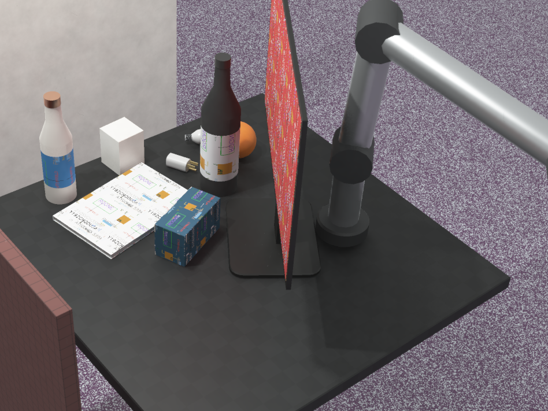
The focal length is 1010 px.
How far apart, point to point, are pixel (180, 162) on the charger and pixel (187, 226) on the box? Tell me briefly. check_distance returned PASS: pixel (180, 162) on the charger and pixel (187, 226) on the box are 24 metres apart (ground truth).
About 0.26 metres, going by the photo. Is 24 metres a typo?

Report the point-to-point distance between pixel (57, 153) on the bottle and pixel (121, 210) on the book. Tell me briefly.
Estimated: 0.16 metres.

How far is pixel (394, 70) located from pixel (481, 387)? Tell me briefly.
About 1.64 metres, straight-line.

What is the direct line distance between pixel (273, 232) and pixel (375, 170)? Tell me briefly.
My estimate is 1.66 metres.

